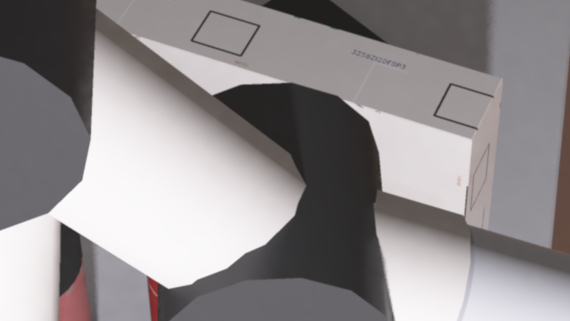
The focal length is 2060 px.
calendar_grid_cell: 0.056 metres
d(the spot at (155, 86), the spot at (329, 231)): 0.1 metres.
